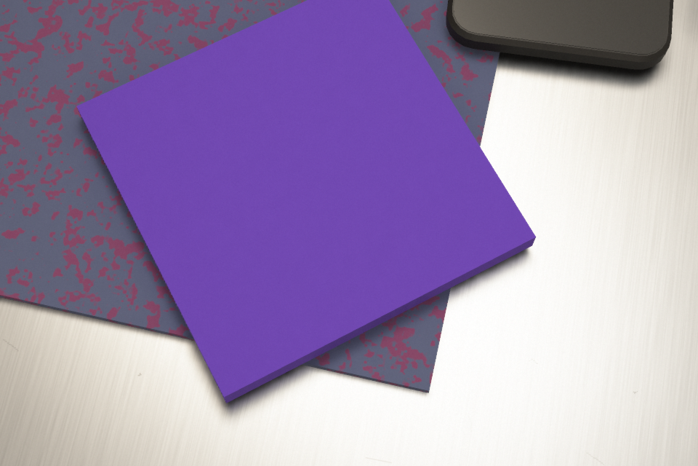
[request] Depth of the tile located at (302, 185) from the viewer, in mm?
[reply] 384 mm.
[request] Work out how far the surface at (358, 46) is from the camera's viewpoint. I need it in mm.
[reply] 401 mm.
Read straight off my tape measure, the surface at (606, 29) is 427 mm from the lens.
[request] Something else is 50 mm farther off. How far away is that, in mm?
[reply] 477 mm.
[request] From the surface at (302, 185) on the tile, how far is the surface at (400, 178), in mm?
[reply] 32 mm.
